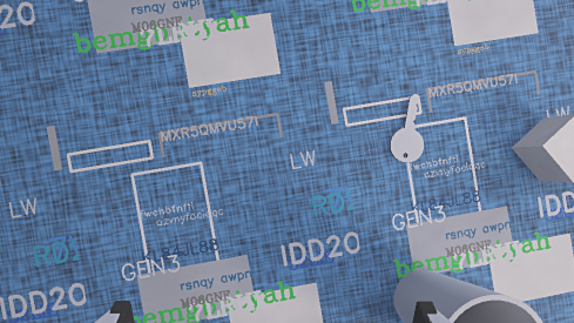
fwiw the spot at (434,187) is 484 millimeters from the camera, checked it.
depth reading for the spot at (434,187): 484 millimeters
